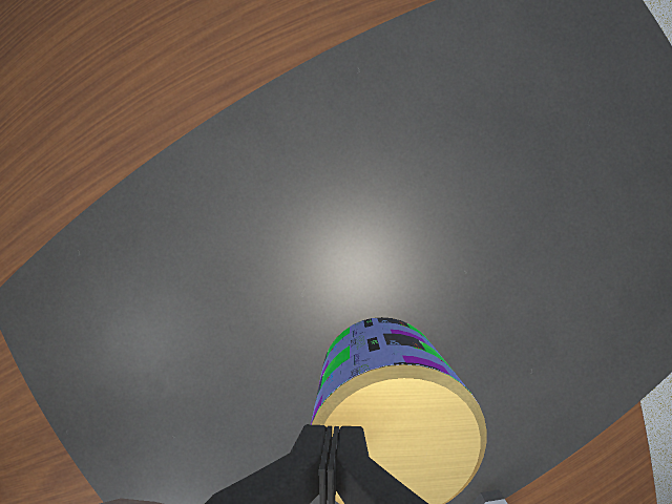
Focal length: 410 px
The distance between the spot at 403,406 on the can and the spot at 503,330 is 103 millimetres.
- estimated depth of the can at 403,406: 111 millimetres.
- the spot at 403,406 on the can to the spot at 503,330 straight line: 103 millimetres.
